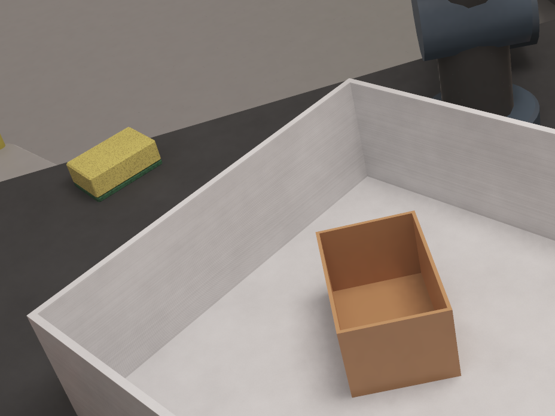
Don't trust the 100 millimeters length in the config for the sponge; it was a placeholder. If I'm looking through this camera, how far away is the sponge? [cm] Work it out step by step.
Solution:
Real span ~ 10.9 cm
Opposite edges: (76, 186), (154, 140)
Apparent span = sqrt((154 - 76)**2 + (186 - 140)**2) = 91 px
Focal length ~ 860 px
Distance = focal length * real span / apparent span = 860 * 10.9 / 91 = 103.0 cm
